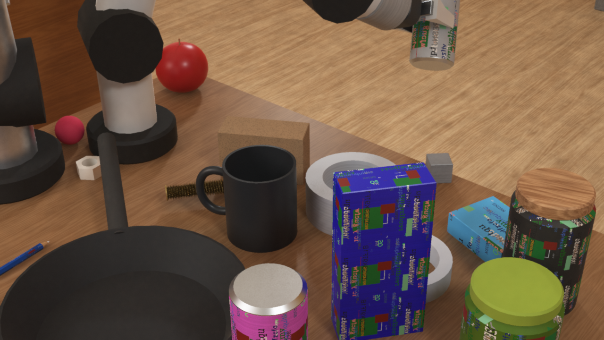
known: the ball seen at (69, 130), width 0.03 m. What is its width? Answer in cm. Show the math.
Actual size = 3.0 cm (as stated)
So the width is 3.0 cm.
